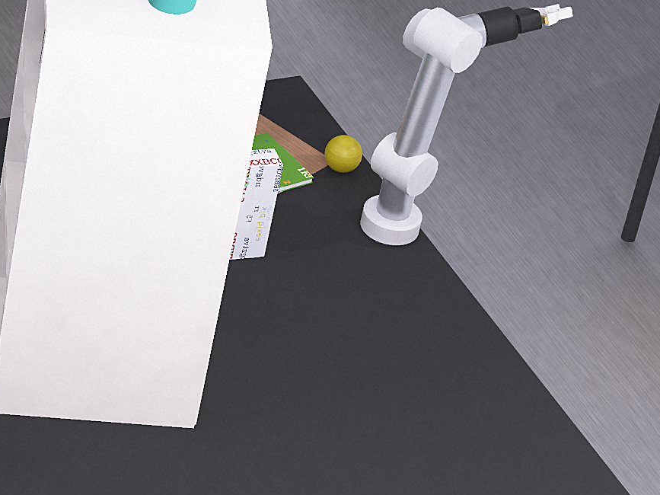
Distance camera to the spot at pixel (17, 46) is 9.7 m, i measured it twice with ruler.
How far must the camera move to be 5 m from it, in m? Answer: 4.7 m
